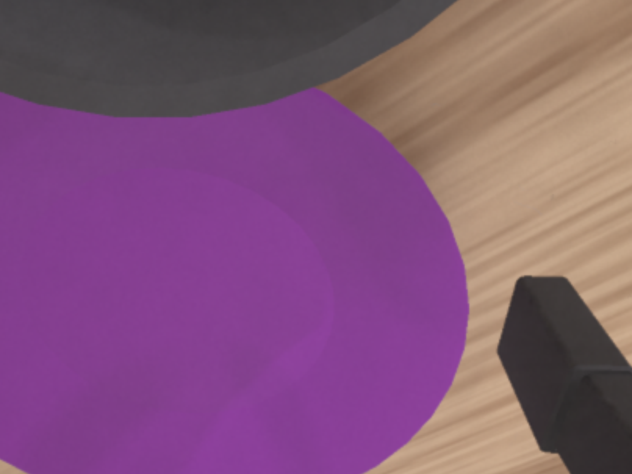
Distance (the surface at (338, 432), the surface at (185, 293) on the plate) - 3.2 in
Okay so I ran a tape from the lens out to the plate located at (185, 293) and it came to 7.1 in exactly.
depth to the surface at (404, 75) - 5.7 in
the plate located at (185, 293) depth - 7.1 in
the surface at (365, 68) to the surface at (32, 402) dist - 6.8 in
